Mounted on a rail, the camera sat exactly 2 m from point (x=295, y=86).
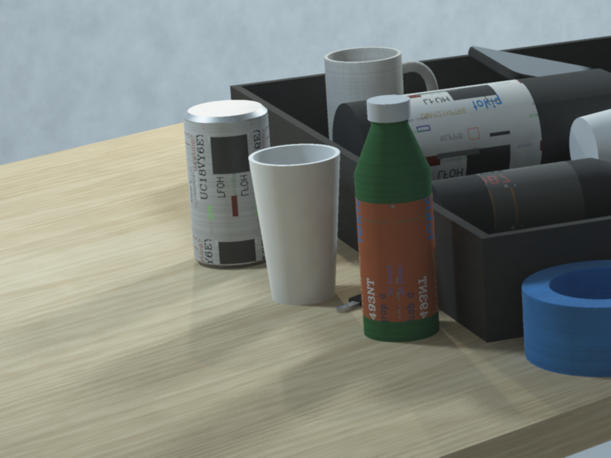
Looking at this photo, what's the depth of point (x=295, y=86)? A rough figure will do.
2 m

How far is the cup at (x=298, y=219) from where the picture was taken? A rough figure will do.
1.6 m

